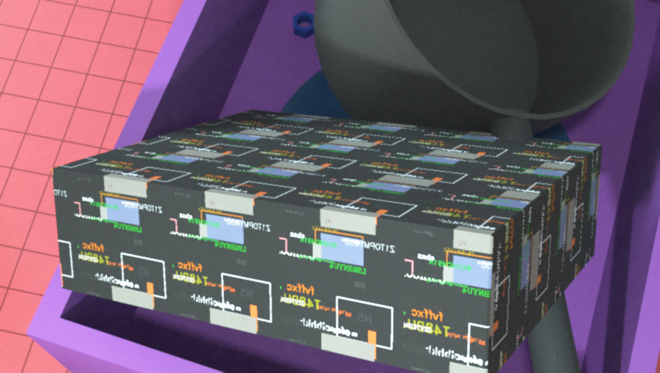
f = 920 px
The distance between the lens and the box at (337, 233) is 0.366 m.
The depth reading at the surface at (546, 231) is 0.4 m.
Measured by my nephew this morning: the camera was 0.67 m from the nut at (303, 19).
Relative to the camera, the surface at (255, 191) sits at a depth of 0.394 m.
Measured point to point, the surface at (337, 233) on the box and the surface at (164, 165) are 0.114 m apart.
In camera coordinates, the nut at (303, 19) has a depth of 0.67 m.
